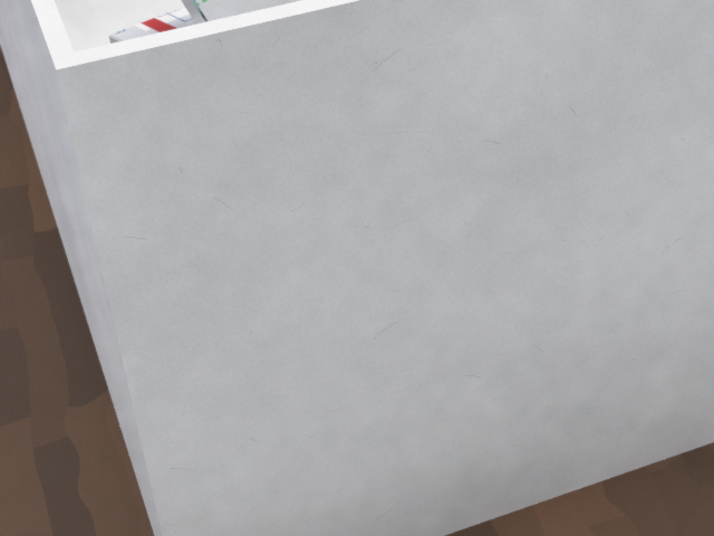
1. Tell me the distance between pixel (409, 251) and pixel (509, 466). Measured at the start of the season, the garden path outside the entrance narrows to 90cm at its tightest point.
11.9cm
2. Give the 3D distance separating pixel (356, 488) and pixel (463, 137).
13.3cm
